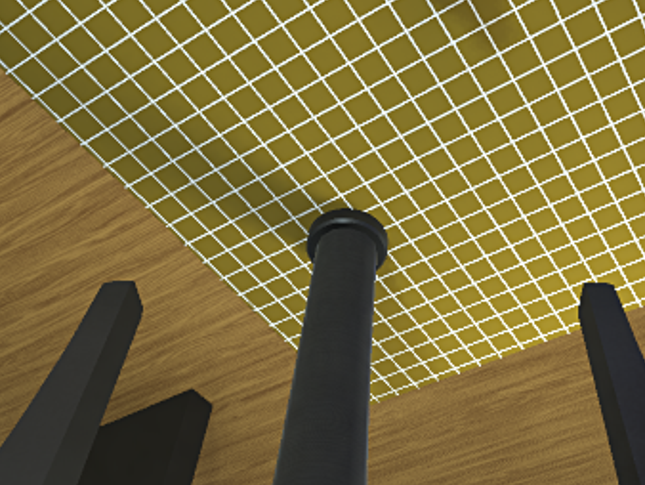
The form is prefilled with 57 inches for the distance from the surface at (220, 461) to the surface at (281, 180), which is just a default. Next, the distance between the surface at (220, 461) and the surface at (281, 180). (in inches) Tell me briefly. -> Roughly 69.8 inches in a straight line.
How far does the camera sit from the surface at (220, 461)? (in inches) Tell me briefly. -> 92.1 inches or so.
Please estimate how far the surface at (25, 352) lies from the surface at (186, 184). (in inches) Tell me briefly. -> Around 58.5 inches, point to point.
